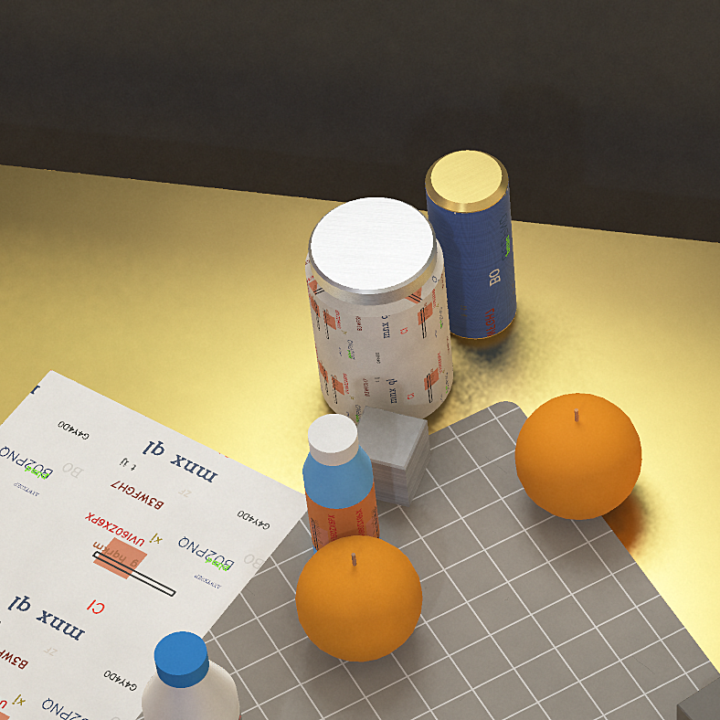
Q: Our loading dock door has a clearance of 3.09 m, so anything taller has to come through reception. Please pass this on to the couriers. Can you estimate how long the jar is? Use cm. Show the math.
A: Distance ≈ 231.4 cm
Endpoints: (368, 197), (387, 410)
Apparent size = √((387 − 368)² + (410 − 197)²) = 214 px
Focal length ≈ 3660 px
Real size = distance × apparent size ÷ focal length = 231.4 × 214 ÷ 3660 = 13.5 cm
